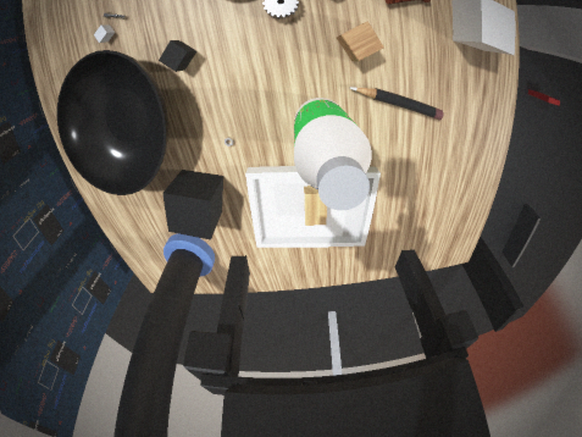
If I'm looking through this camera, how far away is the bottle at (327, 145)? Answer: 5.6 inches.
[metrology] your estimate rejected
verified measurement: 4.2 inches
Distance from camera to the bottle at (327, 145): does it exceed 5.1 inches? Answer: No.
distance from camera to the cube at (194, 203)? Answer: 7.3 inches.
